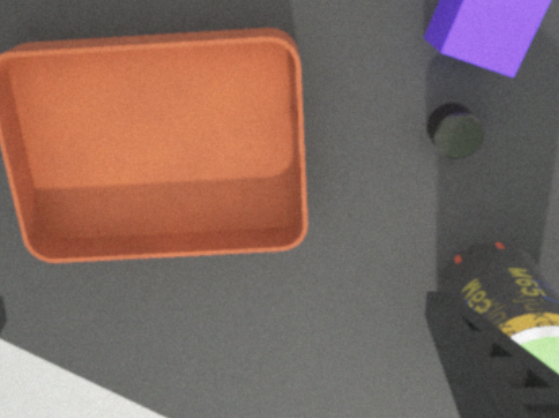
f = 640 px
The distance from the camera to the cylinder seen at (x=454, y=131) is 404 millimeters.
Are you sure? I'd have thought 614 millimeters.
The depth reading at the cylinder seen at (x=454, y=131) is 404 millimeters.
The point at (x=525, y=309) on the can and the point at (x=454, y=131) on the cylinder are 116 millimeters apart.
